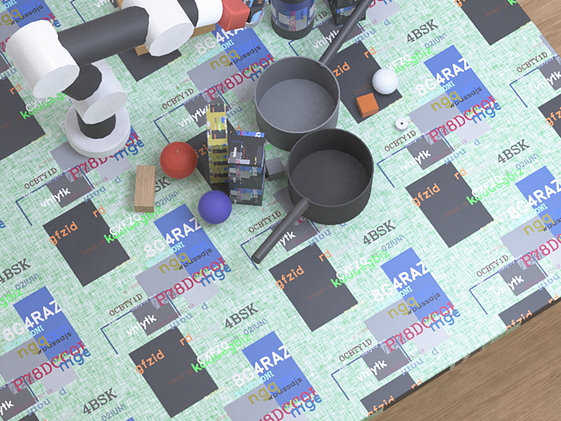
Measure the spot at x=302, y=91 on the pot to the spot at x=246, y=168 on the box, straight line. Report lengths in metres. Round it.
0.3
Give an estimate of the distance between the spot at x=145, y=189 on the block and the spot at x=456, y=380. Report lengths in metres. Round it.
1.1
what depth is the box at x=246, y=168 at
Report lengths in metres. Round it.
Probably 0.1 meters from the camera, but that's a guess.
5.1
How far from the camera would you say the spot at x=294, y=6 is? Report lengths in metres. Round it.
5.2
